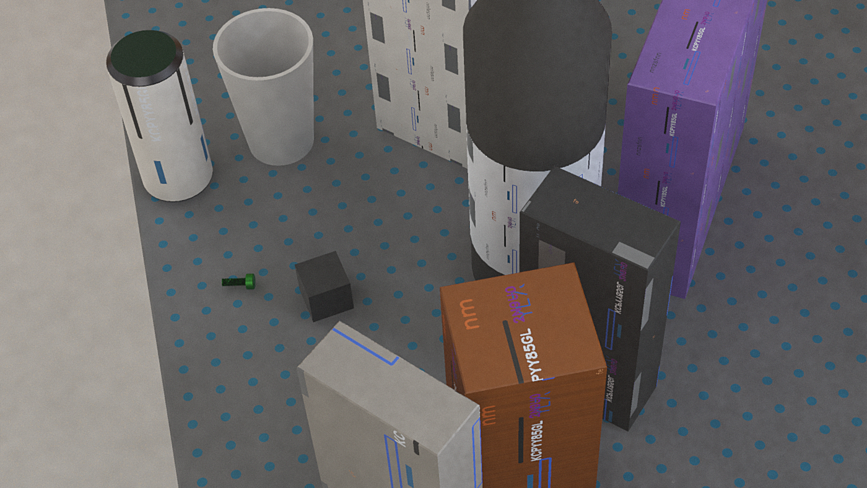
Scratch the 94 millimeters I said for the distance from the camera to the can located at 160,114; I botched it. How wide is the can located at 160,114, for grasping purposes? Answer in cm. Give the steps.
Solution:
Depth ≈ 104.8 cm
Endpoints: (125, 127), (196, 104)
Size in the image = √((196 − 125)² + (127 − 104)²) = 75 px
Focal length ≈ 1490 px
Real size = depth × size in the image ÷ focal length = 104.8 × 75 ÷ 1490 = 5.3 cm
